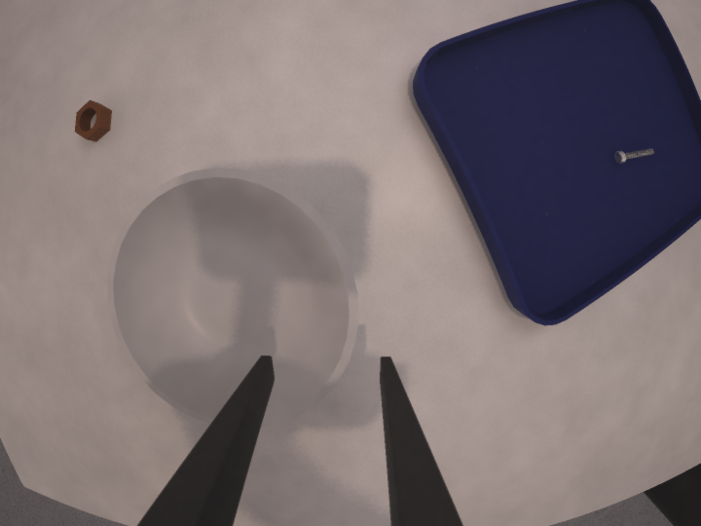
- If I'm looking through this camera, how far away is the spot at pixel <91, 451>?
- ~160 millimeters
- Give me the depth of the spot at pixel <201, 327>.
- ~142 millimeters
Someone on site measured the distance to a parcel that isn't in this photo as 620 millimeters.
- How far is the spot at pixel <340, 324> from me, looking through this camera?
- ~122 millimeters
